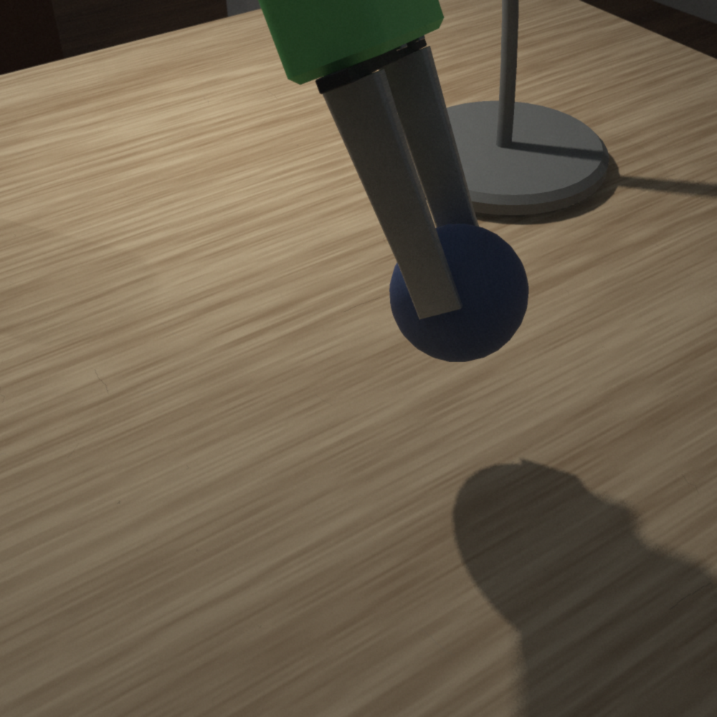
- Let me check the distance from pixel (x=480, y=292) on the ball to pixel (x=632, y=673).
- 175 millimetres
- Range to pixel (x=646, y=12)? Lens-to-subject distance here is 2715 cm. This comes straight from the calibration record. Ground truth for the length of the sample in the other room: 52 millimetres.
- That 2715 cm doesn't fit this picture. I'd estimate 2715 millimetres.
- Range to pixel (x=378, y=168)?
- 419 millimetres
